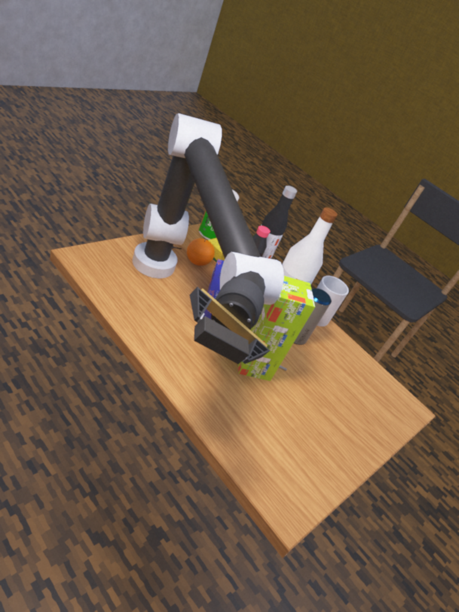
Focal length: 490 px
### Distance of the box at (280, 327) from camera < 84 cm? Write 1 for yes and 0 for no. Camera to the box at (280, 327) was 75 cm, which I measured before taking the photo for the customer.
1.

